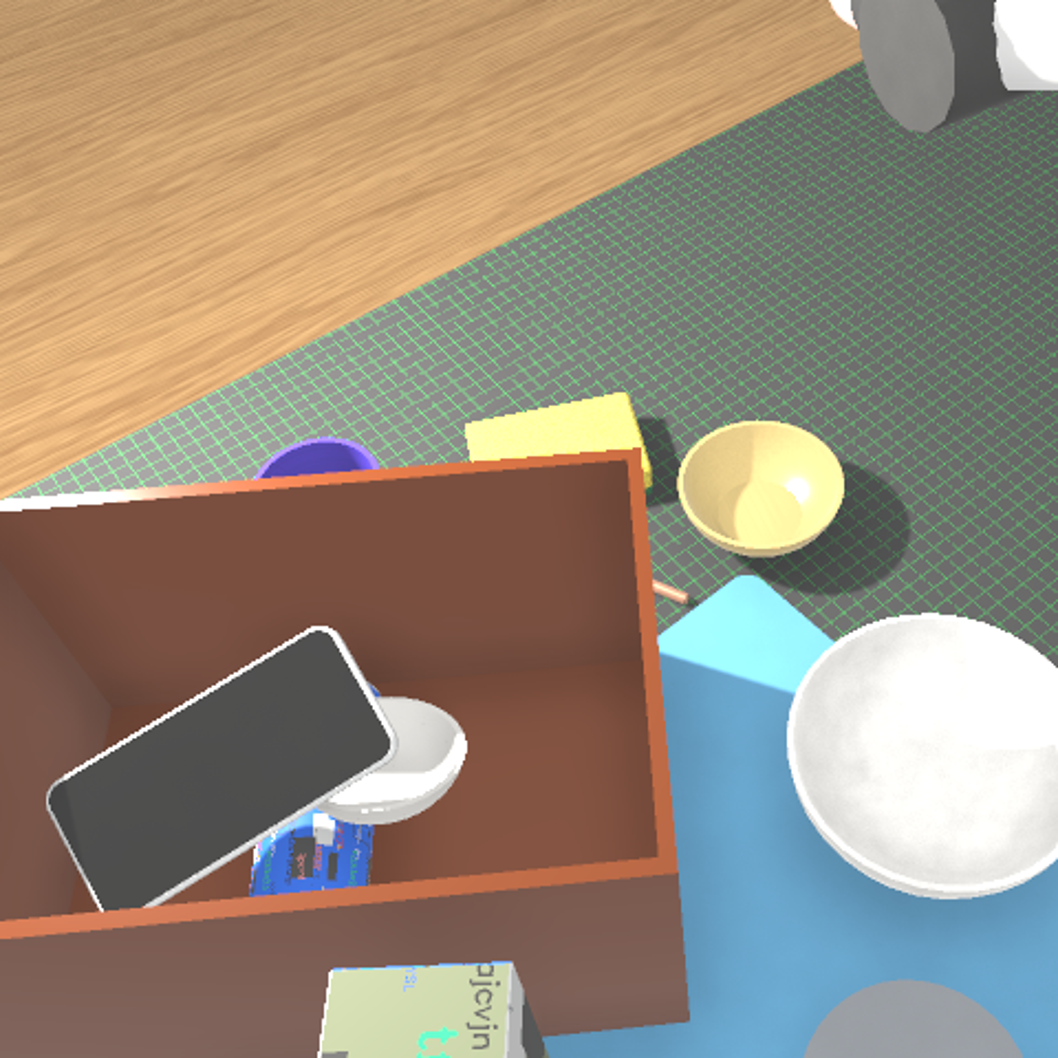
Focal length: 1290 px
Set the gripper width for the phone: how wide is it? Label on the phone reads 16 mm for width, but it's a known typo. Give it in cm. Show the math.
Distance ~ 55.6 cm
Edge pixels: (181, 708), (260, 840)
Apparent size = sqrt((260 - 181)**2 + (840 - 708)**2) = 154 px
Physical size = distance * apparent size / focal length = 55.6 * 154 / 1290 = 6.6 cm
